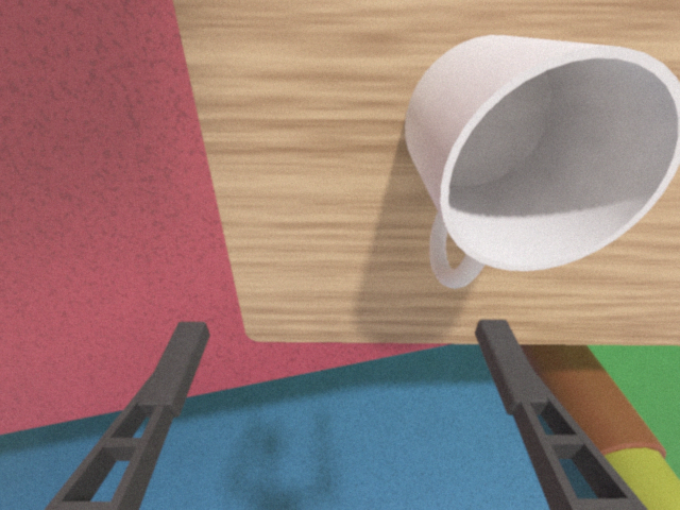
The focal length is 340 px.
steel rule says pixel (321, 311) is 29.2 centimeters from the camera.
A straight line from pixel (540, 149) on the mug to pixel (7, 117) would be 31.9 centimeters long.
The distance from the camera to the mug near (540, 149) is 20.2 centimeters.
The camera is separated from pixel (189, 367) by 10.4 centimeters.
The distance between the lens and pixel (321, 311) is 29.2 centimeters.
